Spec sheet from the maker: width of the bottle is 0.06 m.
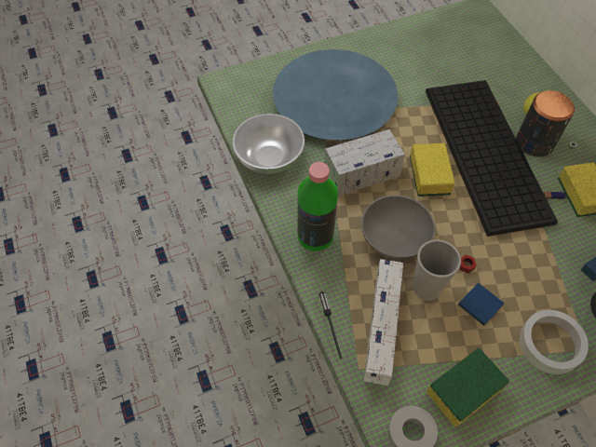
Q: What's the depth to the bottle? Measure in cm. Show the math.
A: True span ≈ 6.0 cm, as given
Edge pixels: (298, 206), (336, 207)
Apparent span = √((336 - 298)² + (207 - 206)²) = 38 px
Focal length ≈ 600 px
Distance from the camera = focal length · true span / apparent span = 600 · 6.0 / 38 = 94.7 cm
